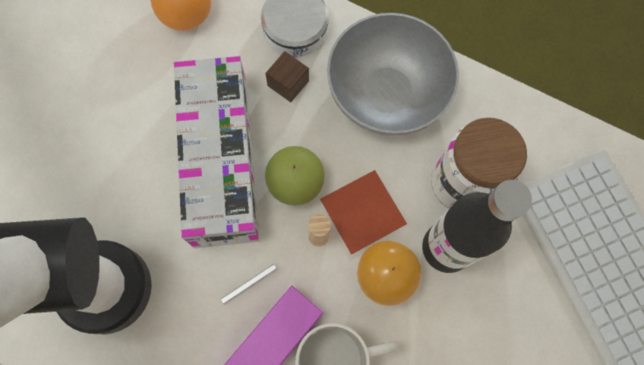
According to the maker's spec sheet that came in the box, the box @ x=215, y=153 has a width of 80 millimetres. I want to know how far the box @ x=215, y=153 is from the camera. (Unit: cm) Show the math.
Real span = 8.0 cm (as stated)
Endpoints: (178, 155), (251, 149)
Apparent span = √((251 − 178)² + (155 − 149)²) = 73 px
Focal length ≈ 580 px
Depth = focal length × real span / apparent span = 580 × 8.0 / 73 = 63.6 cm
